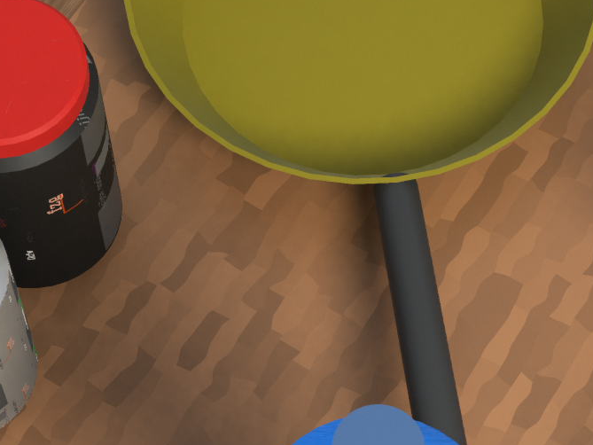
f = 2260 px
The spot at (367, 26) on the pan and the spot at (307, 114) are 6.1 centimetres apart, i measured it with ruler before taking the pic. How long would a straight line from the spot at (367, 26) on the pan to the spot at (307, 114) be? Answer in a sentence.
Going straight from the spot at (367, 26) on the pan to the spot at (307, 114) covers 6.1 centimetres.

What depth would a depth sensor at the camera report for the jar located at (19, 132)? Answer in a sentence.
Along the camera's viewing axis, the jar located at (19, 132) is 98.1 centimetres out.

